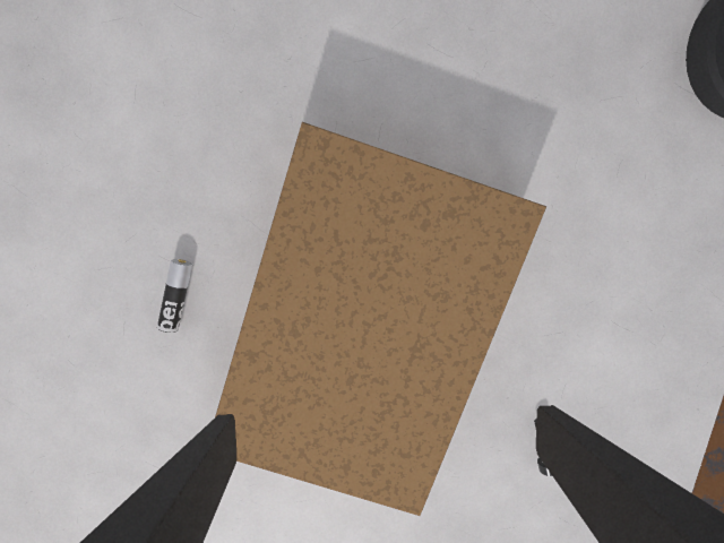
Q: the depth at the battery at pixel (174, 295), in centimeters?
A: 29.5
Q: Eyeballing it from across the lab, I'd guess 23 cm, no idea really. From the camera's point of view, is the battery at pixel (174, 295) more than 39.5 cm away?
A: no
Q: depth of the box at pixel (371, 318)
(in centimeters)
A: 26.6
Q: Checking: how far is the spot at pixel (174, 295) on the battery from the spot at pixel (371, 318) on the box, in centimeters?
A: 13.7
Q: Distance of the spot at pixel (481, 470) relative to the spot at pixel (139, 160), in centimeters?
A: 33.6
